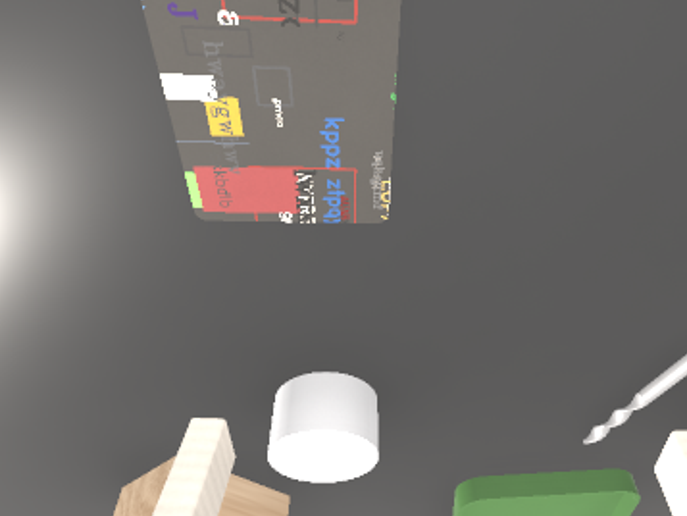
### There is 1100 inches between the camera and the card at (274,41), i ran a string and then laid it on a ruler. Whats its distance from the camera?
Roughly 5 inches. The 1100 inches figure must have the wrong number or unit.

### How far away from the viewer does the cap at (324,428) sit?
7 inches.

